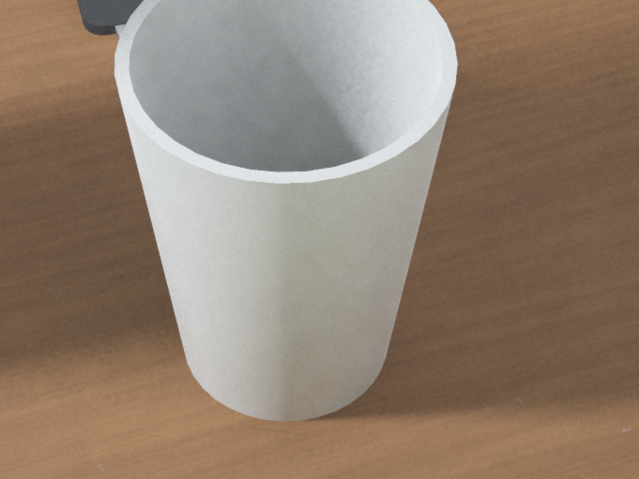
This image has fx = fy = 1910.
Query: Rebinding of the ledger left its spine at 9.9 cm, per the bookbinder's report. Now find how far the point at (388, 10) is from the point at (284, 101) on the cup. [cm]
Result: 4 cm
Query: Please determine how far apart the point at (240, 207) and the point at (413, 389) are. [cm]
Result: 9.4 cm
